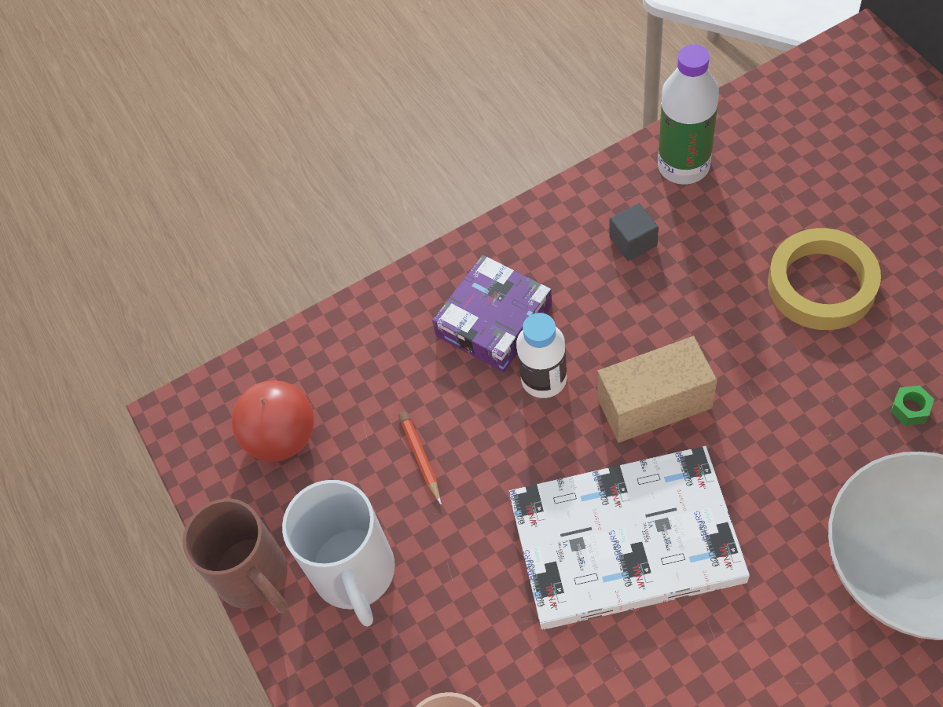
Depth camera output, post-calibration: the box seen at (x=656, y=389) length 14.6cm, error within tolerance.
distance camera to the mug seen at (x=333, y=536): 150.5cm
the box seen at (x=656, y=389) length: 14.6cm
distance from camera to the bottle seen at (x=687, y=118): 160.3cm
